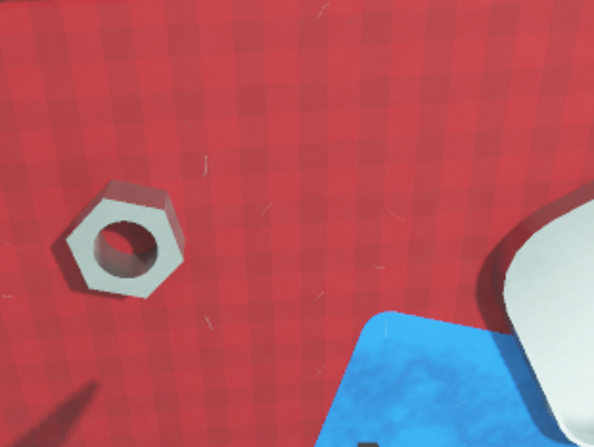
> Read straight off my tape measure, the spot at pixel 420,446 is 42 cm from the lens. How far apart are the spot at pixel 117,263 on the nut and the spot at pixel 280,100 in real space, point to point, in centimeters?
roughly 12.6 cm
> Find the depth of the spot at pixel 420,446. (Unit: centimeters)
42 cm
